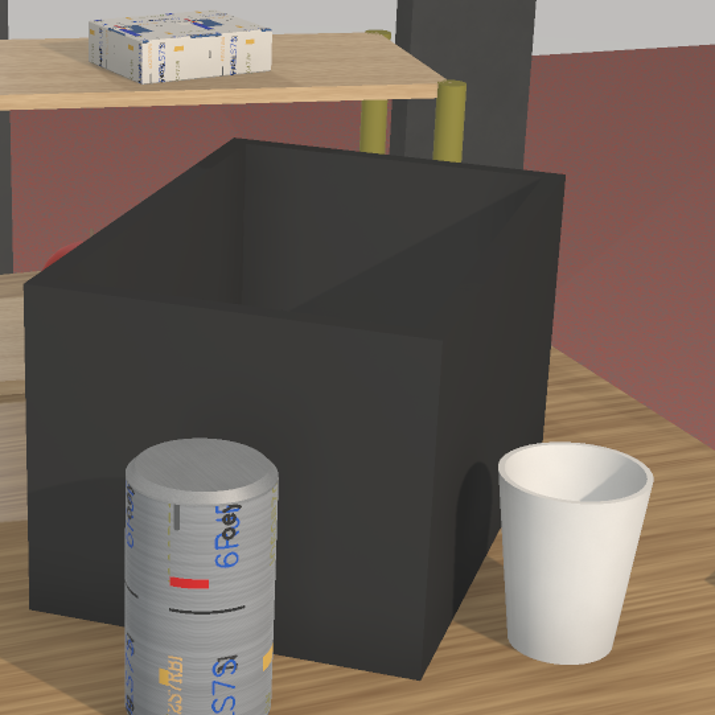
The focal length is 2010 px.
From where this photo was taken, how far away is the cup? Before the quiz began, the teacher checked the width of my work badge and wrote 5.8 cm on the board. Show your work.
Actual size ≈ 6.1 cm
Edges: (504, 553), (635, 553)
Size in pixels = 635 − 504 = 131 px
Depth = focal length × actual size ÷ size in pixels = 2010 × 6.1 ÷ 131 = 93.6 cm
